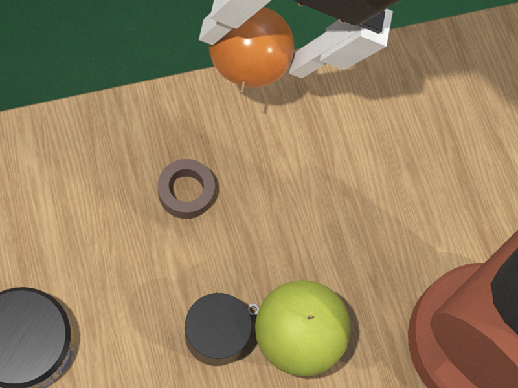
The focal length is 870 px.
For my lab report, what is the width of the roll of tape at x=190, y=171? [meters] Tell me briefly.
Approximately 0.051 metres.
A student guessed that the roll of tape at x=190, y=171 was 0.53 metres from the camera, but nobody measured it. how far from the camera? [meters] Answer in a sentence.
It's roughly 0.803 metres from the lens.
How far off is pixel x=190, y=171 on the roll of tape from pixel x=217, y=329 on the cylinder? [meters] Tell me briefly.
About 0.156 metres.
